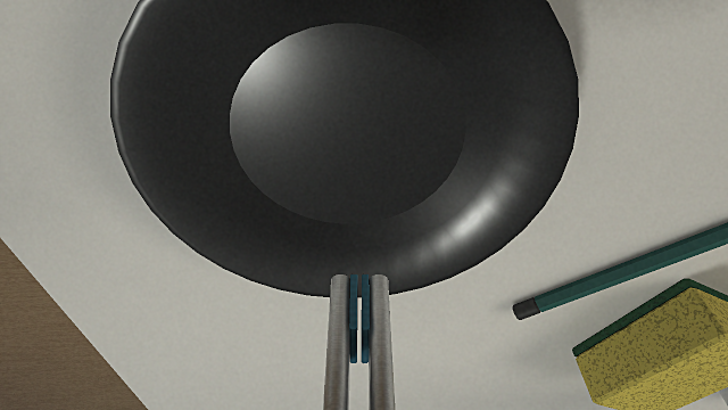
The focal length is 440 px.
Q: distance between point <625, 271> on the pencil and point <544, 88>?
13.9 centimeters

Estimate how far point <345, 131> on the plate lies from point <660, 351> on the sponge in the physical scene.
22.3 centimeters

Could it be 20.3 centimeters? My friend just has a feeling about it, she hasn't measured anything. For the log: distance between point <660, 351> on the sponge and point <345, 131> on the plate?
22.3 centimeters

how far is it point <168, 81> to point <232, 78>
2.2 centimeters

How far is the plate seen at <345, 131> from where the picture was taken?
18 centimeters

